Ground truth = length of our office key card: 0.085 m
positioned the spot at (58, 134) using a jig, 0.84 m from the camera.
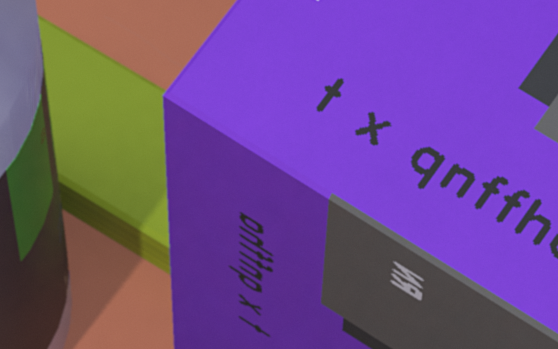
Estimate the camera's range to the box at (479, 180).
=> roughly 0.575 m
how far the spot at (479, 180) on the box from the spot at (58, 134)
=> roughly 0.285 m
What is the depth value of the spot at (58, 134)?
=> 0.84 m
